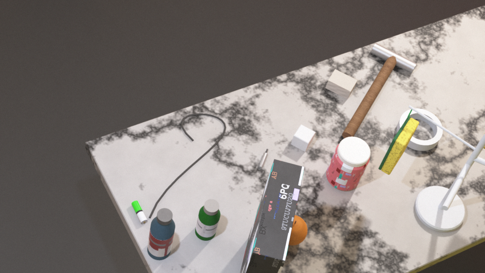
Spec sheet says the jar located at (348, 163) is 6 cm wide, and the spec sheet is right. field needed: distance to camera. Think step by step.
True size ≈ 6.0 cm (from the question)
Opposite edges: (332, 156), (364, 171)
Apparent size = √((364 - 332)² + (171 - 156)²) = 35 px
Focal length ≈ 950 px
Distance = focal length · true size / apparent size = 950 · 6.0 / 35 = 162.9 cm
